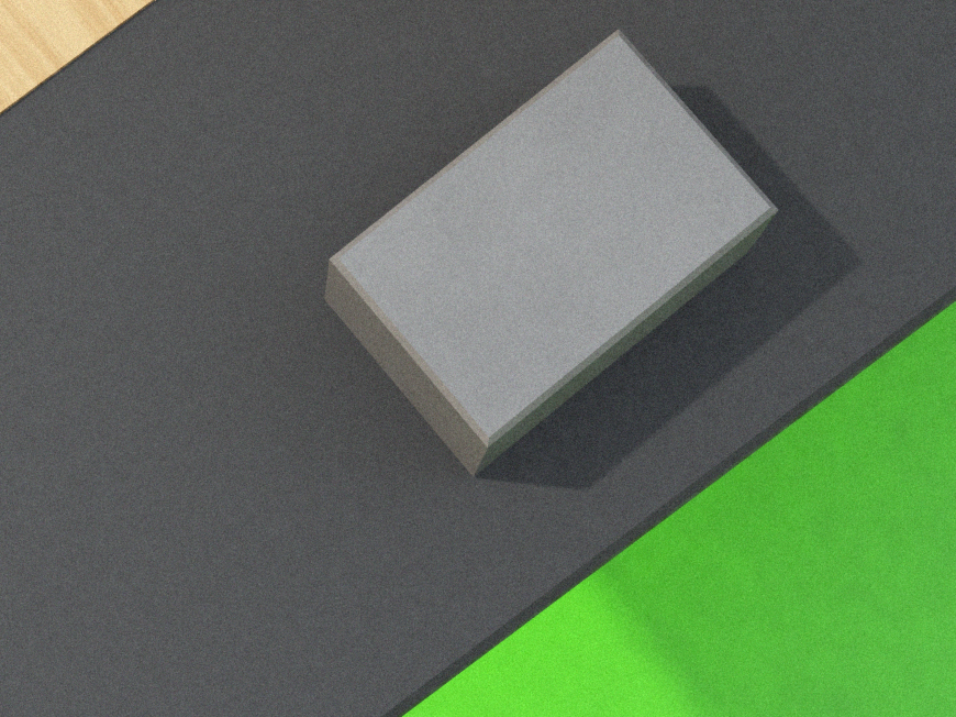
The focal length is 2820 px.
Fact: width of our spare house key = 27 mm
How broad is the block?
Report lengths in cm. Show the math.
Depth ~ 58.5 cm
Edge pixels: (466, 150), (628, 349)
Size in pixels = sqrt((628 - 466)**2 + (349 - 150)**2) = 257 px
Actual size = depth * size in pixels / focal length = 58.5 * 257 / 2820 = 5.3 cm
